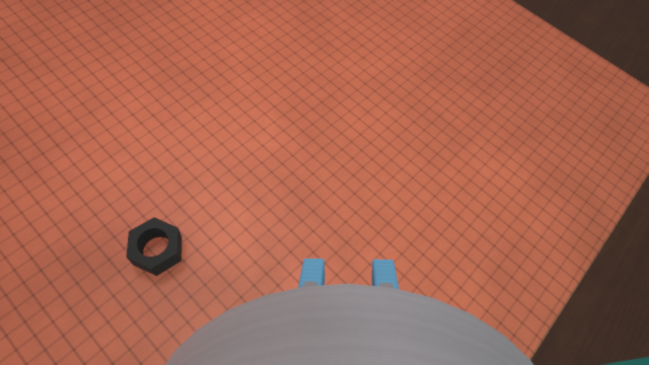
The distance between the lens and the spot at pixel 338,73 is 401 mm.
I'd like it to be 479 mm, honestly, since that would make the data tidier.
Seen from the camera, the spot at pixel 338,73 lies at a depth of 401 mm.
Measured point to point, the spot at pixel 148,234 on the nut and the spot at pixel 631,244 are 1355 mm apart.
